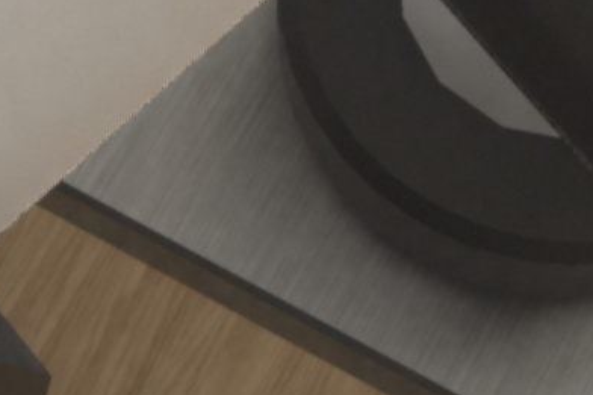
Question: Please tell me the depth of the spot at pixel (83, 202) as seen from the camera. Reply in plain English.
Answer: It's roughly 56.9 cm from the lens.

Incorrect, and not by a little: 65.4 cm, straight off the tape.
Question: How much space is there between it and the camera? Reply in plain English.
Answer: 65.4 cm, going by the figure you gave.

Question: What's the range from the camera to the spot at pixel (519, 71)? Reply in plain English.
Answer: That's 51.5 cm.

